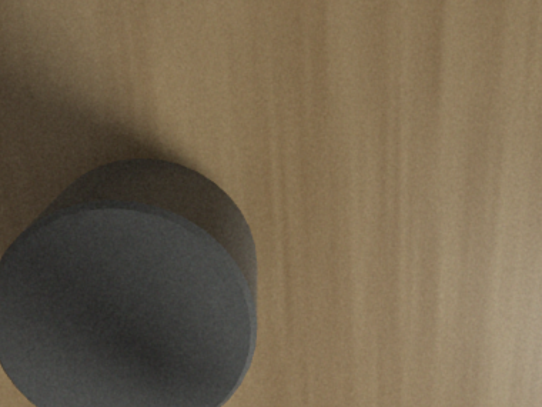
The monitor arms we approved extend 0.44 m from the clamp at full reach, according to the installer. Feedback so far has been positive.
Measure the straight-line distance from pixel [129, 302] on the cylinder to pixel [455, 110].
0.08 m
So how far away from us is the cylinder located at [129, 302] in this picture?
0.11 m
